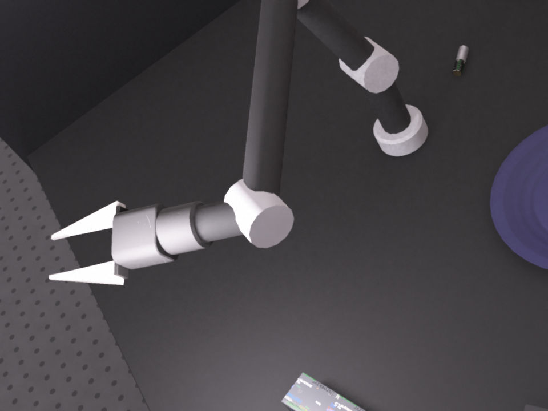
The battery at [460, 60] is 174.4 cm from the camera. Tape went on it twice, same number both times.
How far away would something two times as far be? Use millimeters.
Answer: 3488 millimeters.
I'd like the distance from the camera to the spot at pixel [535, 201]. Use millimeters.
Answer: 1505 millimeters.
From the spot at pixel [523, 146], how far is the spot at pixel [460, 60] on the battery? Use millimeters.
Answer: 264 millimeters.
